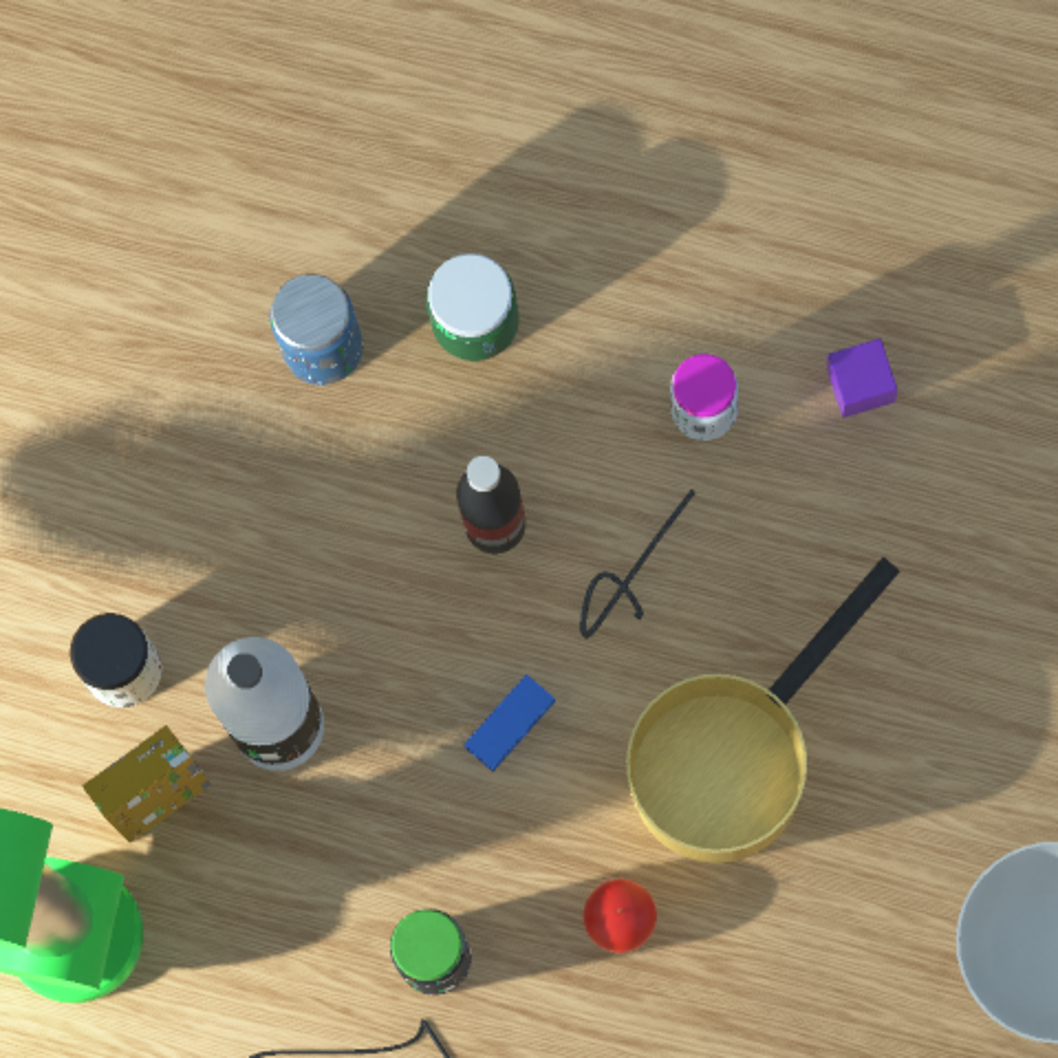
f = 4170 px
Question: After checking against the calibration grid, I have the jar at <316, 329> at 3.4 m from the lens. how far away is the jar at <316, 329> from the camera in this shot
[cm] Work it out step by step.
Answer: Depth ≈ 340.0 cm, as given
There's nothing to calculate: the depth is 340.0 cm.
